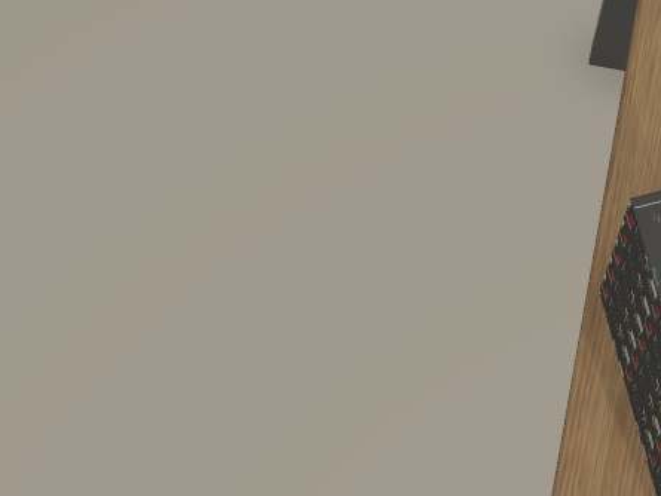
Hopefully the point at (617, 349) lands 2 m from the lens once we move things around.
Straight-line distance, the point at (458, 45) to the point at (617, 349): 1 m.
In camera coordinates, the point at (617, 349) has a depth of 2.77 m.
